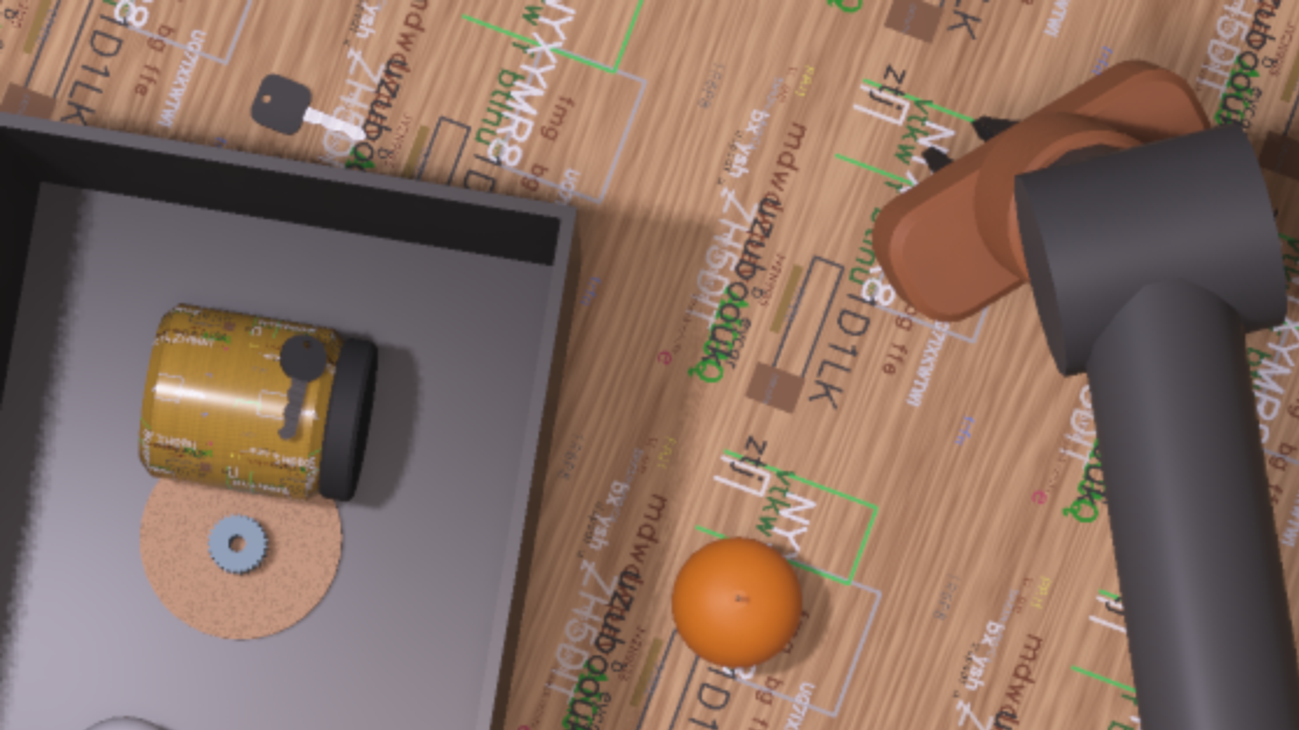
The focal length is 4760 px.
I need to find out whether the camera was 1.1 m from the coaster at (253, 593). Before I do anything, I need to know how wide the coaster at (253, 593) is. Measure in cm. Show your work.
Depth ~ 220.0 cm
Edge pixels: (140, 553), (335, 573)
Size in pixels = sqrt((335 - 140)**2 + (573 - 553)**2) = 196 px
Physical size = depth * size in pixels / focal length = 220.0 * 196 / 4760 = 9.1 cm
